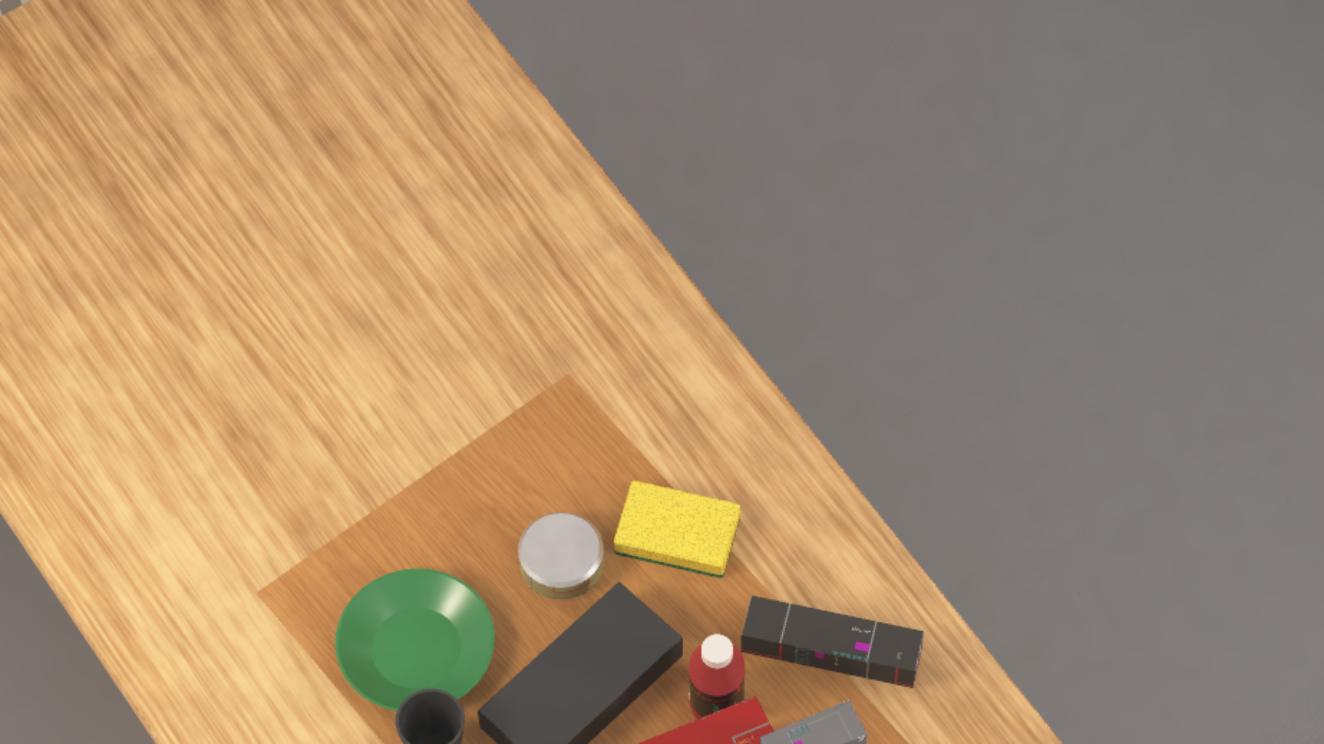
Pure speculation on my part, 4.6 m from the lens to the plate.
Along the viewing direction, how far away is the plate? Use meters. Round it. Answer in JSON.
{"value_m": 3.5}
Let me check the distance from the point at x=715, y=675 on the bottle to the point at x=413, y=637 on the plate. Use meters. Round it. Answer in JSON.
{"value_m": 0.3}
